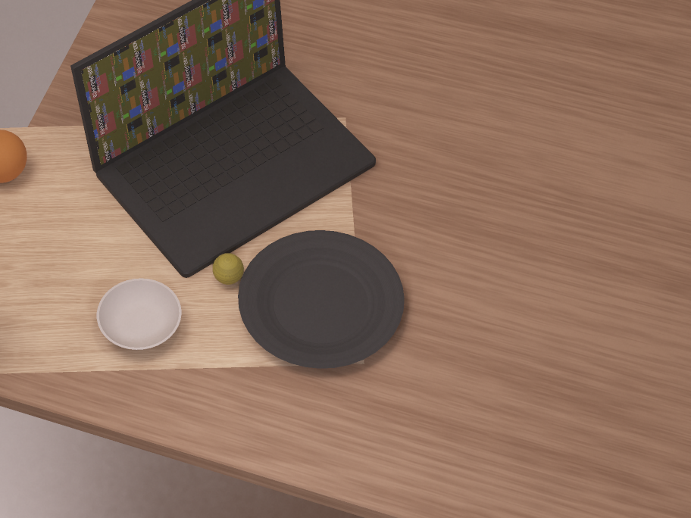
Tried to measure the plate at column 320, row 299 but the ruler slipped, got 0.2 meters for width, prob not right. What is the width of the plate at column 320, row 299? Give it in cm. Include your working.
Distance: about 212.1 cm
Edge pixels: (238, 299), (404, 299)
Apparent size = 404 - 238 = 166 px
Focal length: about 1700 px
True size = distance * apparent size / focal length = 212.1 * 166 / 1700 = 20.7 cm
